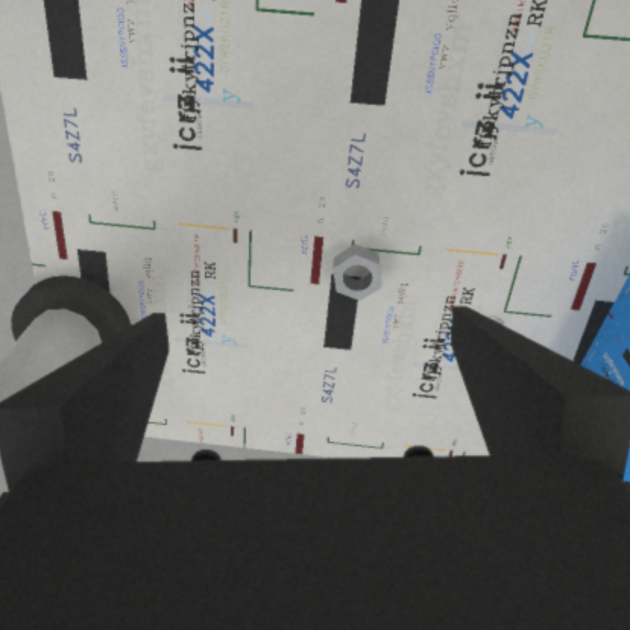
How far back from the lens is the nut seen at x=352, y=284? ~42.6 cm
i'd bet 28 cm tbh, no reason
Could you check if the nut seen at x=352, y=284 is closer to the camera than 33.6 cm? no
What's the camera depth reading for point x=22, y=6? ~34.3 cm
